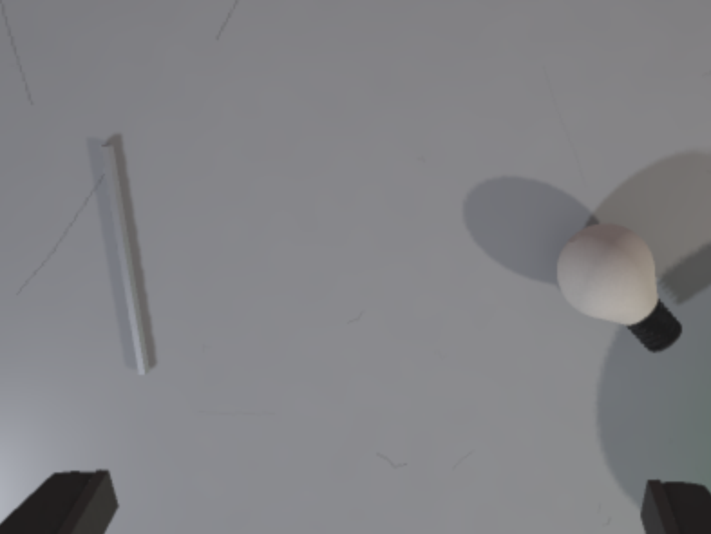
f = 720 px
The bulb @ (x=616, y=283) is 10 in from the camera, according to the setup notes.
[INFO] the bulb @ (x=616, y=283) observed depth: 10 in
